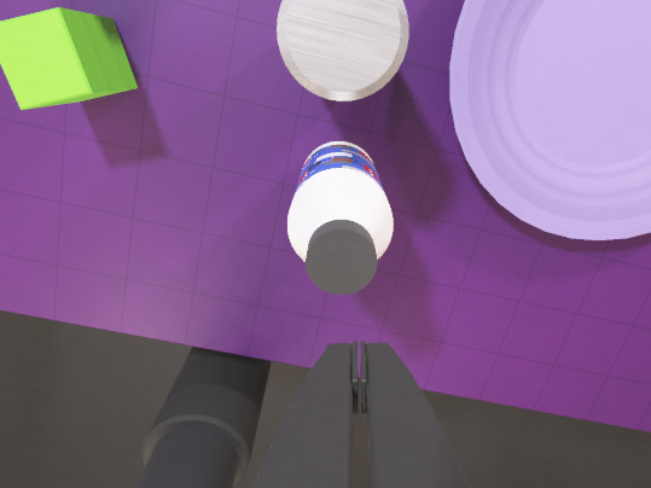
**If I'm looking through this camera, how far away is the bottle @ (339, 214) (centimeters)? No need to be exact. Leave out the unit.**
21

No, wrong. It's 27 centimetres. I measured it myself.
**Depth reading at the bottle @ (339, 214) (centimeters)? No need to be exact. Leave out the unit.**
27

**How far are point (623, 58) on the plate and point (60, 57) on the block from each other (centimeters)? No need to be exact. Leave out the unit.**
45

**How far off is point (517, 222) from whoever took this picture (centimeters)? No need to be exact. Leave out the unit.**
45

